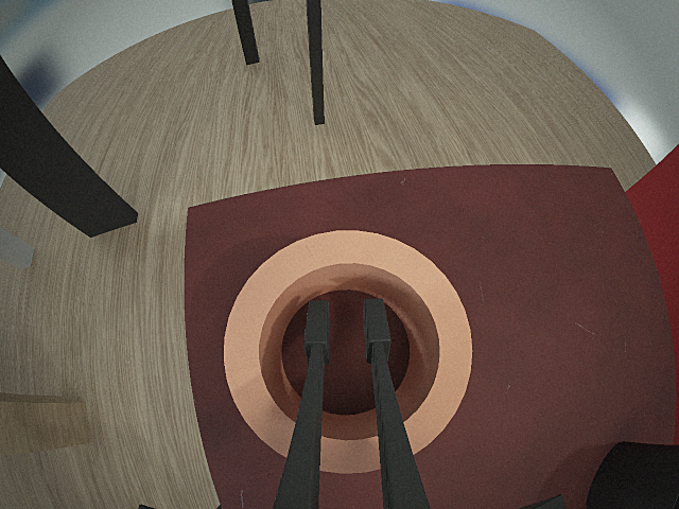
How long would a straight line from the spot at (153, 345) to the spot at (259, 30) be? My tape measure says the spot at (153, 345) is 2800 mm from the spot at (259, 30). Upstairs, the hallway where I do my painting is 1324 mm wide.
2800 mm

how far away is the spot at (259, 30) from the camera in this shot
about 1882 mm

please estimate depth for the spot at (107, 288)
about 927 mm

